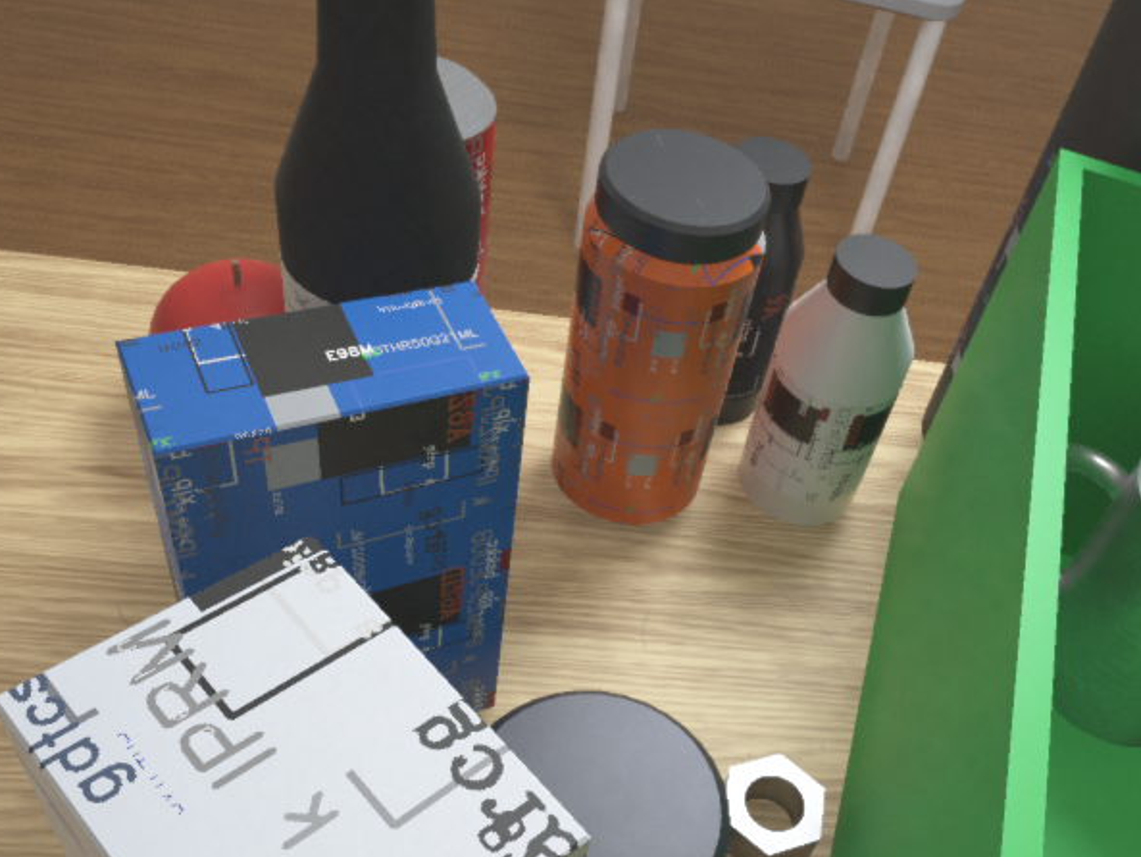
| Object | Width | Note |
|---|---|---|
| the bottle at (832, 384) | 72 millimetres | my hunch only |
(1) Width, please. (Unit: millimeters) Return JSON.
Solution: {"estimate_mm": 49}
